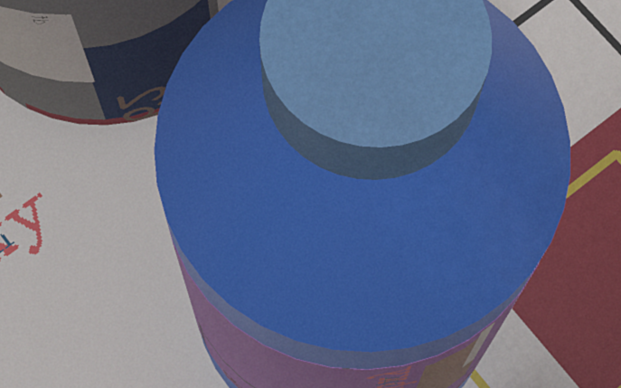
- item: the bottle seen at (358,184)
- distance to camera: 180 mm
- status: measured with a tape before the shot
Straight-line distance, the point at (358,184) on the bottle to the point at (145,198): 120 mm.
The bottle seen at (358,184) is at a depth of 180 mm.
